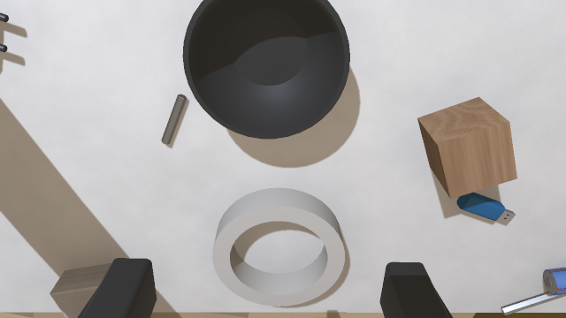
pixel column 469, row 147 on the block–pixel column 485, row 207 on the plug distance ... 3.3 inches
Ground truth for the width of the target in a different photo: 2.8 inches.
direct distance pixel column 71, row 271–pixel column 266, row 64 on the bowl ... 9.8 inches
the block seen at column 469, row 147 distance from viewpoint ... 9.6 inches
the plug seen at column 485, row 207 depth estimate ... 12 inches
